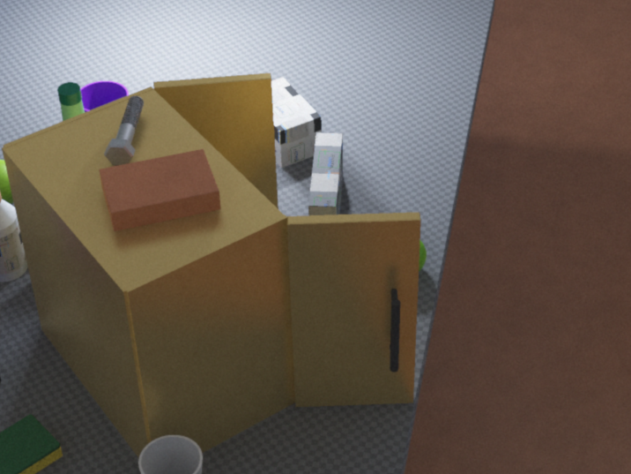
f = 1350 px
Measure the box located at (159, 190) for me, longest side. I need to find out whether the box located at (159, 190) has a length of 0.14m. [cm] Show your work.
Depth ≈ 154.8 cm
Edges: (106, 200), (214, 178)
Size in the image = sqrt((214 - 106)^2 + (200 - 178)^2) = 110 px
Physical size = depth * size in the image / focal length = 154.8 * 110 / 1350 = 12.6 cm
